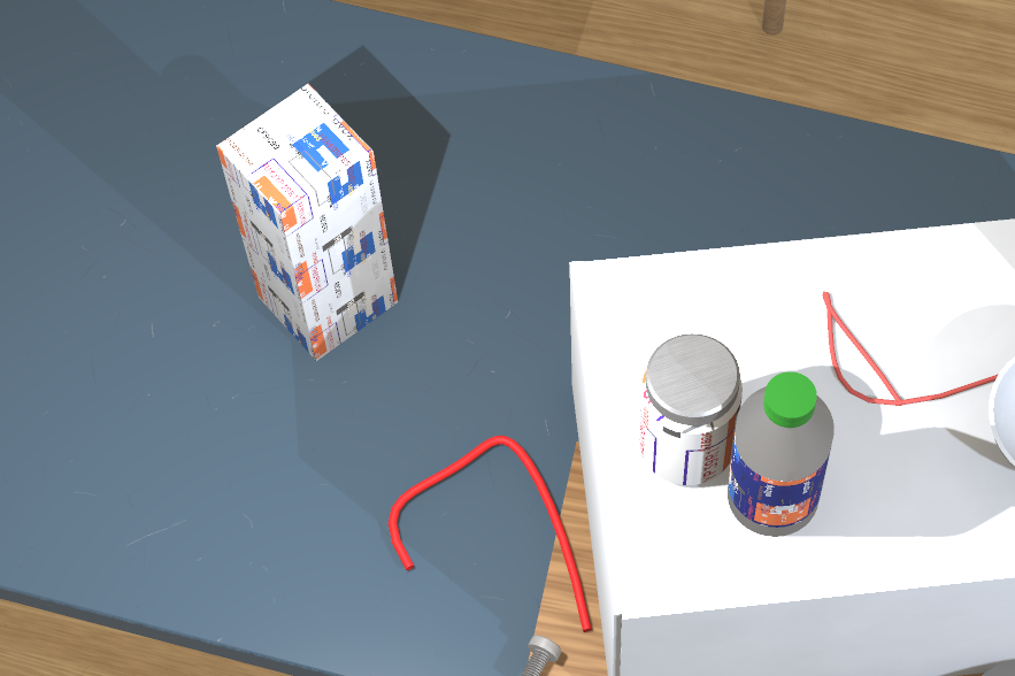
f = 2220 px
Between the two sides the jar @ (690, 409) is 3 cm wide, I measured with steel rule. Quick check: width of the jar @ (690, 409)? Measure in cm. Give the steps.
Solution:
Physical span ~ 3.0 cm, as given
No estimate is needed, so the answer is 3.0 cm.
